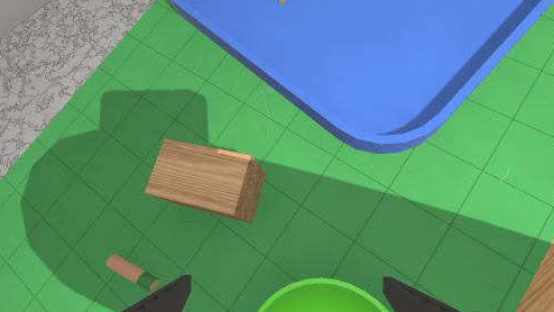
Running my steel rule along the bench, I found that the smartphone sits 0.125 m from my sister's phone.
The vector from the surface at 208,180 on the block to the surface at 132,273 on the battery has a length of 0.101 m.
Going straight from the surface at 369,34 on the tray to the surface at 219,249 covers 0.219 m.
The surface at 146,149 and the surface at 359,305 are 0.214 m apart.
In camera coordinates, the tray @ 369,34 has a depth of 0.267 m.
